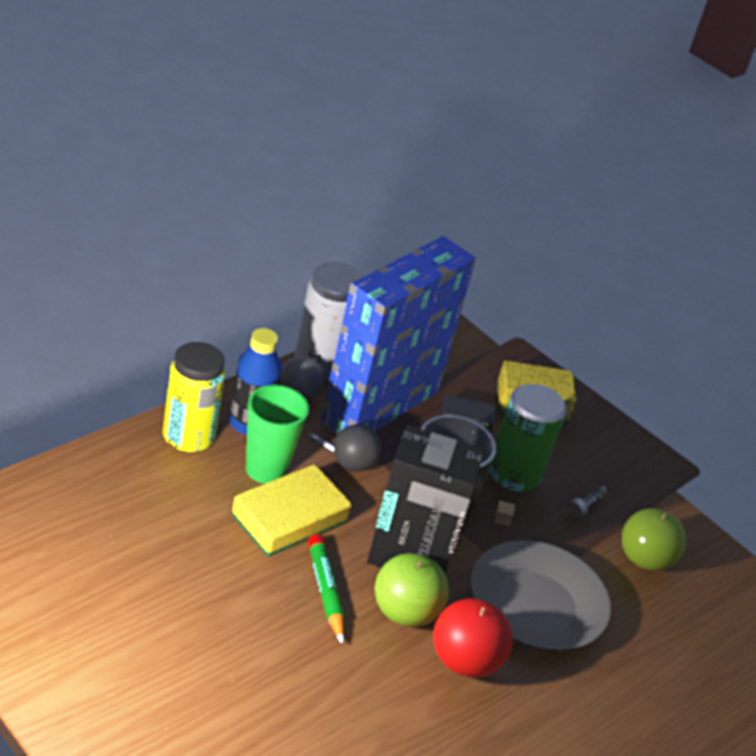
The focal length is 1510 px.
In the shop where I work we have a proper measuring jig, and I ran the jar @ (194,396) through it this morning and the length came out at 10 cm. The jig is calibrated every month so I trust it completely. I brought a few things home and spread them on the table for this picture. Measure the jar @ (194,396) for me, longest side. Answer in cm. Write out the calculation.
Real span ≈ 10.0 cm (your figure)
Answer: 10.0 cm
